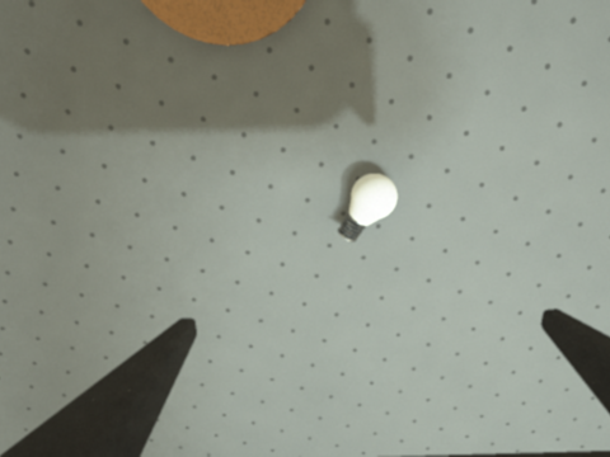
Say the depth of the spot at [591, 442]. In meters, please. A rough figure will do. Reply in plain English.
Maybe 0.27 meters.
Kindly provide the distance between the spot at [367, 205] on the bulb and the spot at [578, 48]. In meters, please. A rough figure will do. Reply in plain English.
That's roughly 0.12 meters.
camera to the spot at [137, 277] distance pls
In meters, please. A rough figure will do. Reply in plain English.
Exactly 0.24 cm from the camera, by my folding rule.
Roughly 0.24 meters. The 0.24 cm figure must have the wrong number or unit.
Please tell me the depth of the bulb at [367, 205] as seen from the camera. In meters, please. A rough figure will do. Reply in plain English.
The camera is 0.19 meters from the bulb at [367, 205].
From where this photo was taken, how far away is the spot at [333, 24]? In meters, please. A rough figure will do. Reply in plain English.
0.18 meters from the camera.
